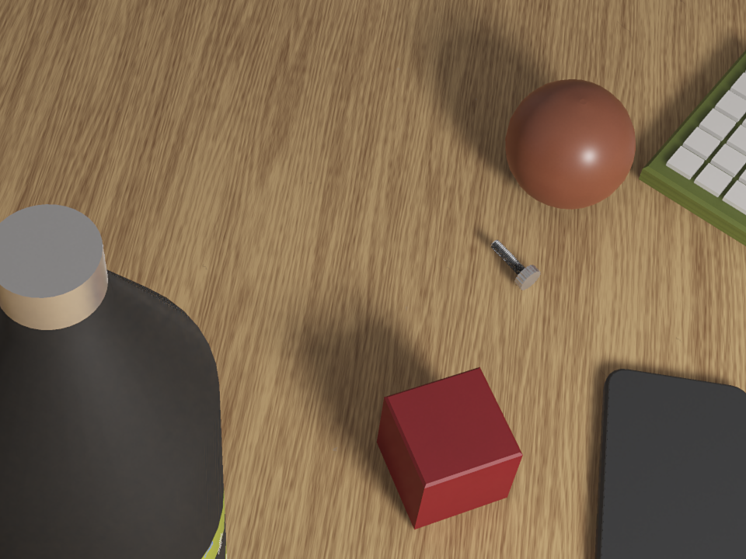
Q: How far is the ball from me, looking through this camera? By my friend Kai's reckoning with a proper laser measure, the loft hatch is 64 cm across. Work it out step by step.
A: Actual span ≈ 7.0 cm
Endpoints: (505, 144), (635, 144)
Span in the image = 635 - 505 = 130 px
Focal length ≈ 1370 px
Depth = focal length × actual span / span in the image = 1370 × 7.0 / 130 = 73.8 cm
